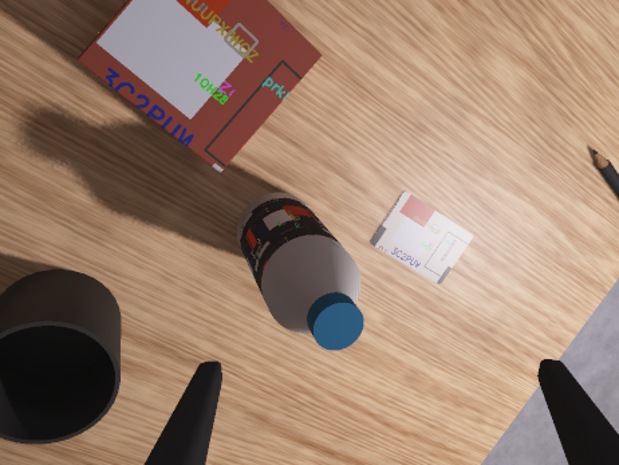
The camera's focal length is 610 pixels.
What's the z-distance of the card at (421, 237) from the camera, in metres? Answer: It's 0.52 m away.
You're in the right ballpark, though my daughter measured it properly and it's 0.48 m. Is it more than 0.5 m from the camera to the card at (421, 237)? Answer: No.
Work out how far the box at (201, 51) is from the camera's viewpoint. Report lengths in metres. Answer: 0.34 m from the camera.
